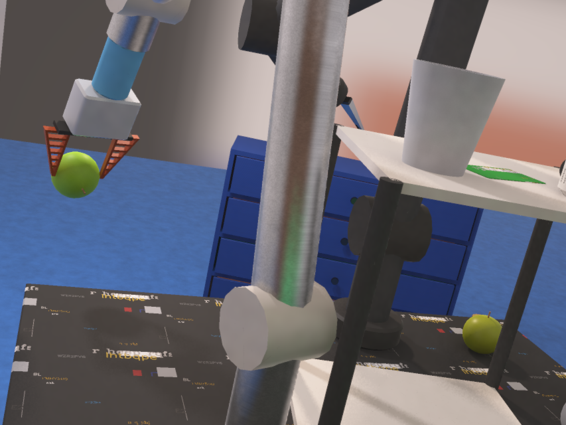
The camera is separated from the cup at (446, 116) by 62.5cm.
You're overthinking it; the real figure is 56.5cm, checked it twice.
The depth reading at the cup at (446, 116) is 56.5cm.
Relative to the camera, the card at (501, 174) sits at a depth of 65.2cm.
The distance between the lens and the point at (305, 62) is 49.8cm.
